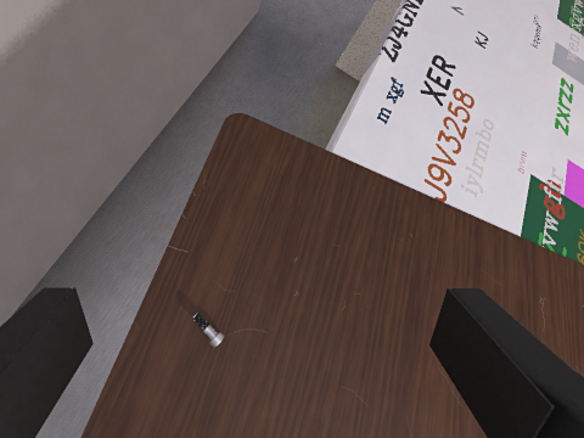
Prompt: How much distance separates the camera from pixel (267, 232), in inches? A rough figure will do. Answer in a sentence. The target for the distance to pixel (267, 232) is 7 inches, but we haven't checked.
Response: In camera coordinates, pixel (267, 232) has a depth of 9 inches.

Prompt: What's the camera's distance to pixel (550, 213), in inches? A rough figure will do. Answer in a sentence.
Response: Along the camera's viewing axis, pixel (550, 213) is 13 inches out.

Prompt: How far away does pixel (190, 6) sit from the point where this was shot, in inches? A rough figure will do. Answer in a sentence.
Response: Pixel (190, 6) has a depth from the camera of 25 inches.

